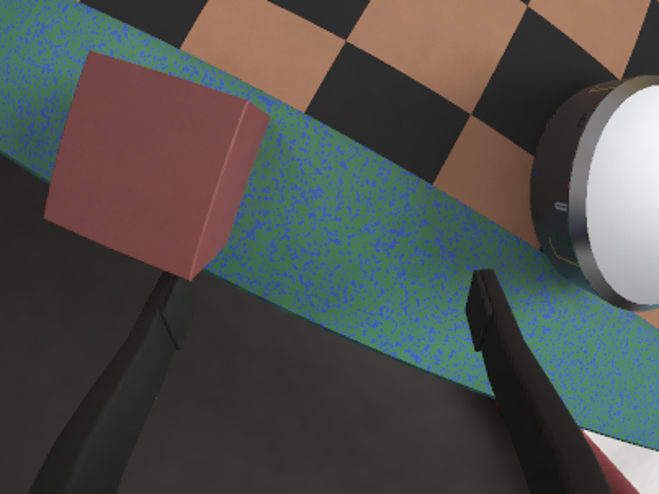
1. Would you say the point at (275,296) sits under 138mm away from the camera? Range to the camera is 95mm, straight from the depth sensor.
Yes
